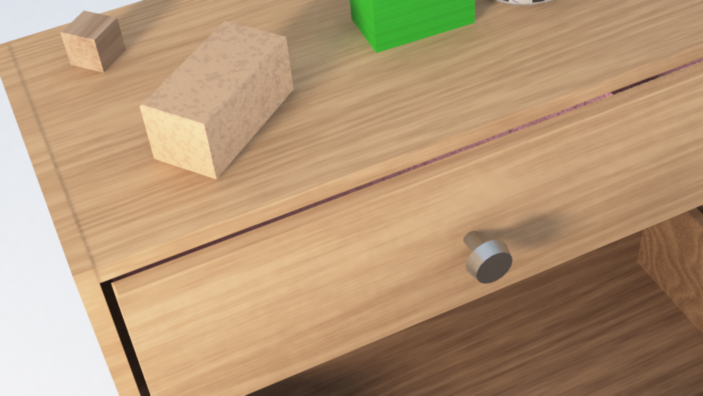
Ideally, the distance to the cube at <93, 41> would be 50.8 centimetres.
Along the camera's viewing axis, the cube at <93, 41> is 63 centimetres out.
